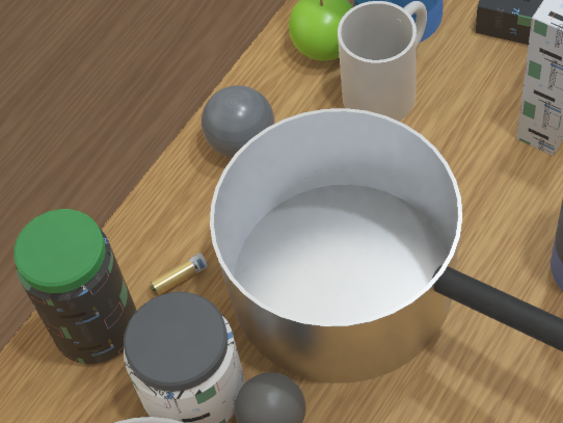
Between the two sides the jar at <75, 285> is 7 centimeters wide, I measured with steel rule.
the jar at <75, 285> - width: 7 centimeters
